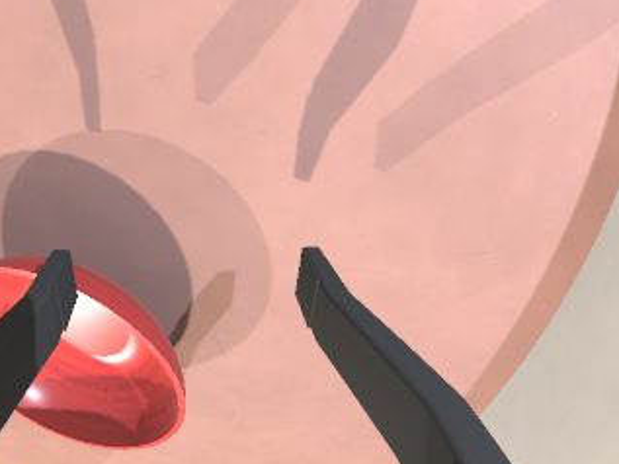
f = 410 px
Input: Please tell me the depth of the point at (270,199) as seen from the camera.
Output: about 16.8 cm
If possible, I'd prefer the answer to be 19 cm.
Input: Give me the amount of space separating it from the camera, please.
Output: about 16.8 cm
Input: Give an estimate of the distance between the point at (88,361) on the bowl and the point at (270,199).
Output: about 15.6 cm
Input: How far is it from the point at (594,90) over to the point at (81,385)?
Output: about 31.8 cm
